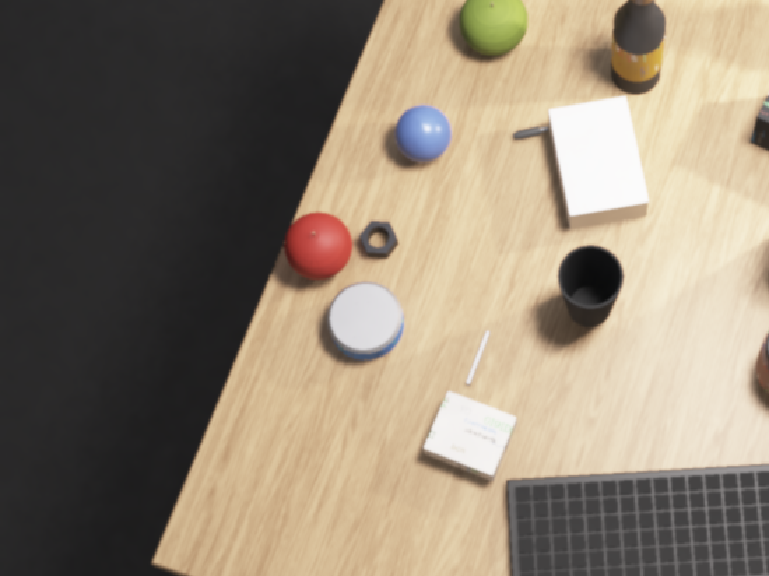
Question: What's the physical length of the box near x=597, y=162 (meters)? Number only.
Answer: 0.14

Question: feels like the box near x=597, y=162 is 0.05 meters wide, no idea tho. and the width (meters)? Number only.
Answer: 0.09

